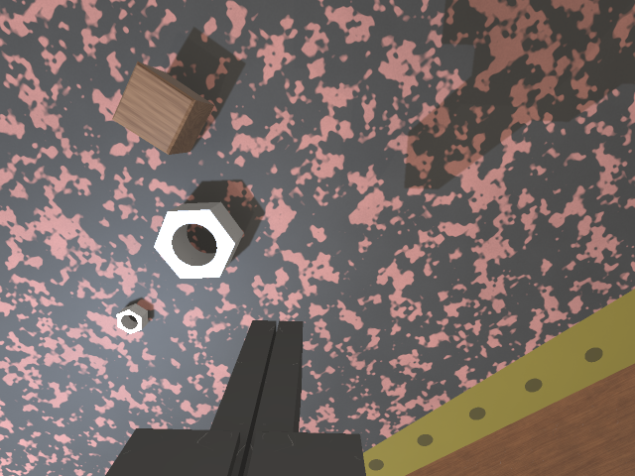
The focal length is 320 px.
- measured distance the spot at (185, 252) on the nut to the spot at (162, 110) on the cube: 2.5 inches
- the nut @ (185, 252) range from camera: 6.1 inches
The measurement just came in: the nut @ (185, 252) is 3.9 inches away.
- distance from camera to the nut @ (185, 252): 3.9 inches
